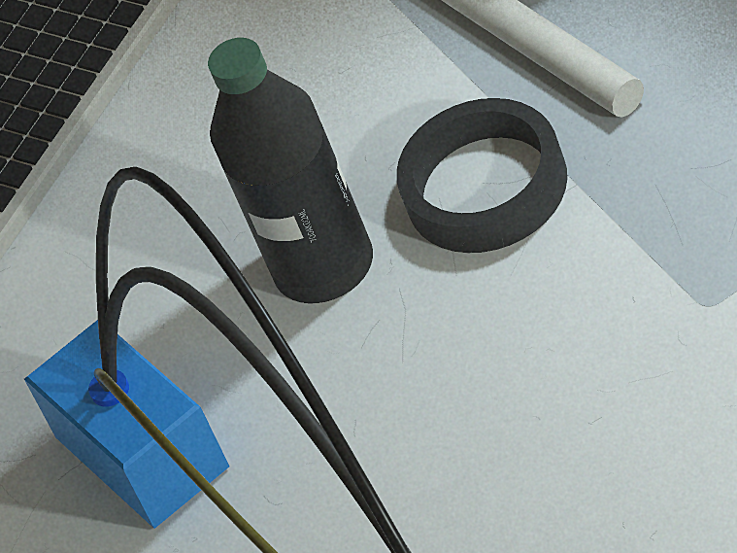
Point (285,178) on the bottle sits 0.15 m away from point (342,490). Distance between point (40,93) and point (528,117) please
0.27 m

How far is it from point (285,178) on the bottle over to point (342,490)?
0.15 m

